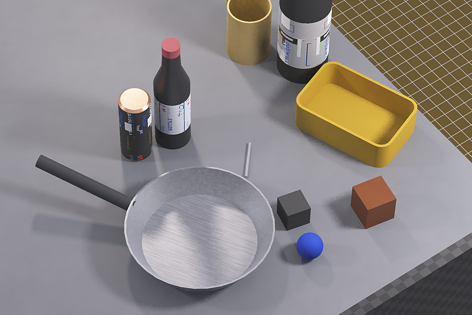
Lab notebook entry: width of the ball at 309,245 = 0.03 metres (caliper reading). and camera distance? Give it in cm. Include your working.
Actual span = 3.0 cm, as given
Edge pixels: (296, 245), (323, 245)
Span in pixels = 323 - 296 = 27 px
Focal length ≈ 1910 px
Distance = focal length * actual span / span in pixels = 1910 * 3.0 / 27 = 212.2 cm
